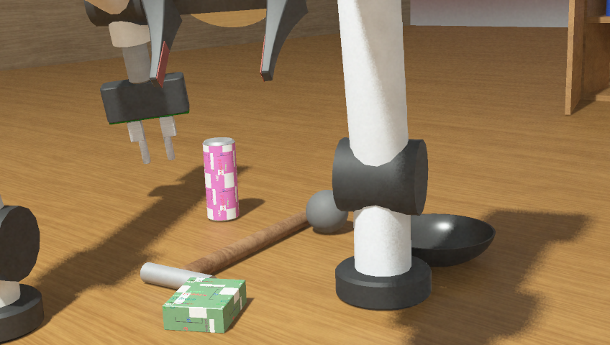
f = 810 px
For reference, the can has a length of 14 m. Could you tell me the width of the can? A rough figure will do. ~5 centimeters
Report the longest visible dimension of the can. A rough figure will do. Roughly 14 centimeters. The 14 m figure must have the wrong number or unit.
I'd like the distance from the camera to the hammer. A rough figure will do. ~111 centimeters
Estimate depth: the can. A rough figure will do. ~132 centimeters
